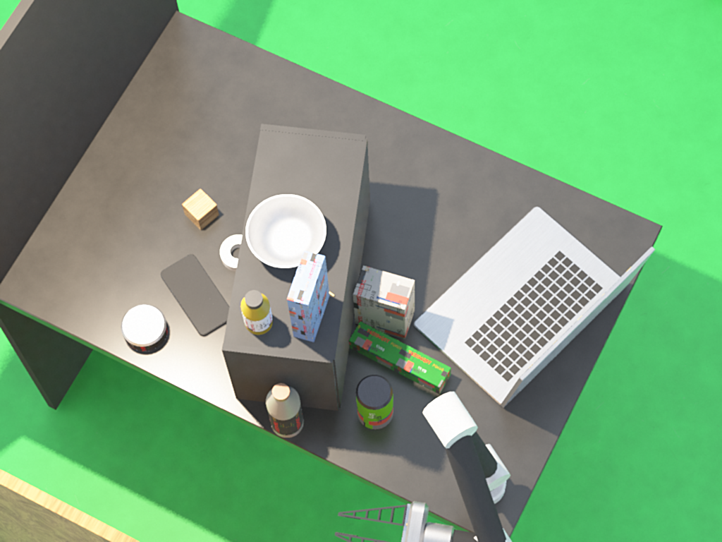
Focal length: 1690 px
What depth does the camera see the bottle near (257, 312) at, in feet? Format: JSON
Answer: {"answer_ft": 9.3}
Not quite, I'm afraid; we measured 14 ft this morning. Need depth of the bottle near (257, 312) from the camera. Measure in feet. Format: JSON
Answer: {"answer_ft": 14}
